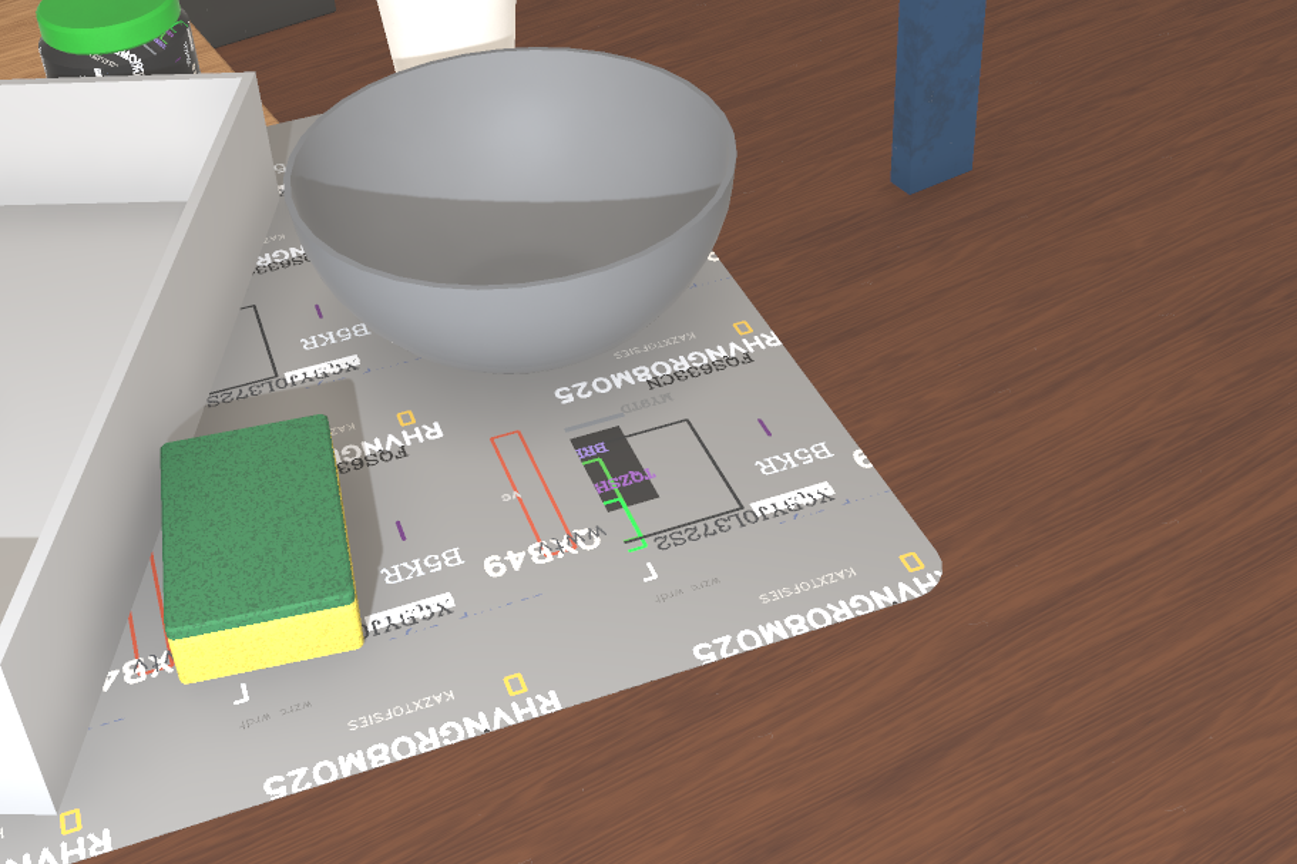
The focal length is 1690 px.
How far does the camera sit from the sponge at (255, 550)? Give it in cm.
62.7 cm
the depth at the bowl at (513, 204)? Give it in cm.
83 cm
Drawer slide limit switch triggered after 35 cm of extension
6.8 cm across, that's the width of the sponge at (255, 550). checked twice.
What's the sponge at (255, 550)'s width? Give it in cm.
6.8 cm
